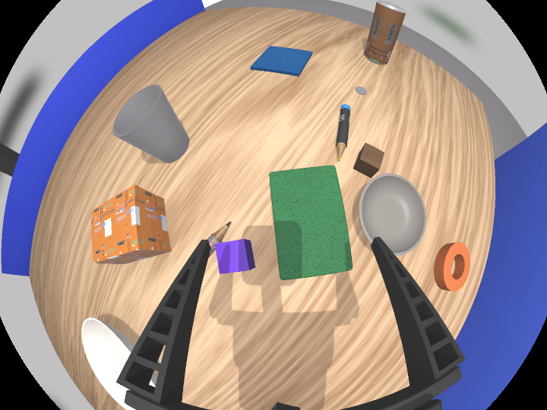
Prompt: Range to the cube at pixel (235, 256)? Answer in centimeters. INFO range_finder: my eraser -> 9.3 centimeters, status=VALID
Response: 15.8 cm

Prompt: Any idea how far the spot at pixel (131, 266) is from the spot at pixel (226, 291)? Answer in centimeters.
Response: 15 cm

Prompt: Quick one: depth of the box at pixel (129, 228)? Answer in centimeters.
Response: 14.4 cm

